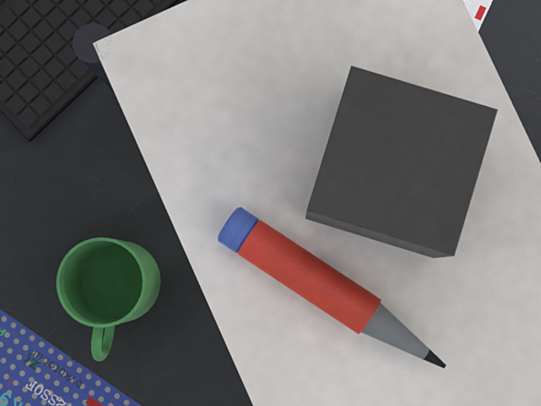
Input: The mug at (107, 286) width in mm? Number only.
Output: 91
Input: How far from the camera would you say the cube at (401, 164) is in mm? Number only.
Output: 380
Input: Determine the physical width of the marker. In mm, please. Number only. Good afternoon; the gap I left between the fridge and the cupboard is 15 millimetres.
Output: 18
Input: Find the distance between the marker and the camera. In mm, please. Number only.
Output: 419
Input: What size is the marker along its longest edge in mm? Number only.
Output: 112
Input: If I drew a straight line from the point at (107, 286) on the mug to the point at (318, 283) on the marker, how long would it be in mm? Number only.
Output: 663
